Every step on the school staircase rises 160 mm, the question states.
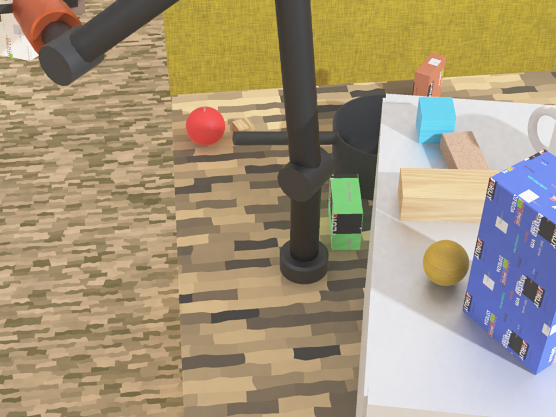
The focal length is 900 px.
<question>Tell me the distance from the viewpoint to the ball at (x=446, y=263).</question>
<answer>819 mm.</answer>
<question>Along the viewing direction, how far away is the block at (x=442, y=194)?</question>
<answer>895 mm.</answer>
